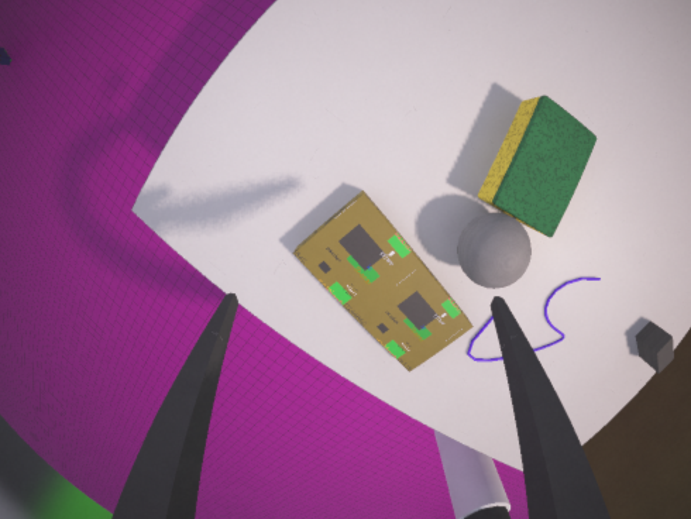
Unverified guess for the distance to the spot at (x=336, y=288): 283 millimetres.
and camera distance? 245 millimetres
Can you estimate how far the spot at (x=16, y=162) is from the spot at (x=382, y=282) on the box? 2083 millimetres
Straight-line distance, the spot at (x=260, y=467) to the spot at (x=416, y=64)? 1998 millimetres
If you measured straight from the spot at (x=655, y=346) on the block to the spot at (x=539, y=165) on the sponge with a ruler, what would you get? 284 millimetres
